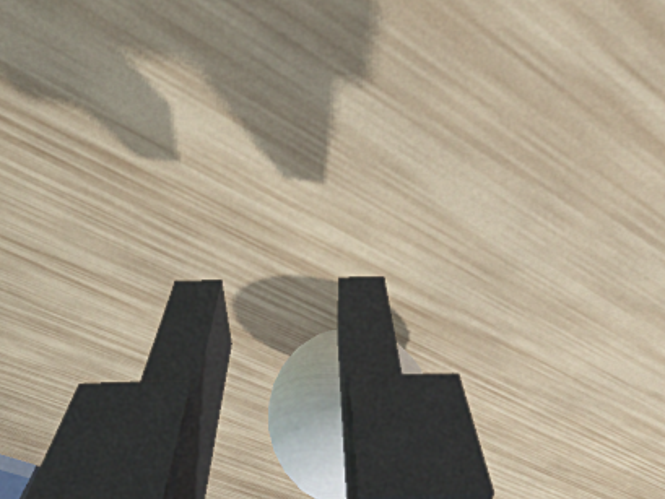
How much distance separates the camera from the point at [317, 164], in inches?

Around 6.1 in

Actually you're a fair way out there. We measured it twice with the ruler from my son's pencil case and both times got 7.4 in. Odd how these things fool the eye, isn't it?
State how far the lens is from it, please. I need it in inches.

7.4 in

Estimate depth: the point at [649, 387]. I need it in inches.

Around 10.9 in

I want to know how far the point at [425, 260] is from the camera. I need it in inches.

Around 8.7 in

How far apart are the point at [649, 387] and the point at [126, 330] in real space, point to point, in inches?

Around 11.7 in

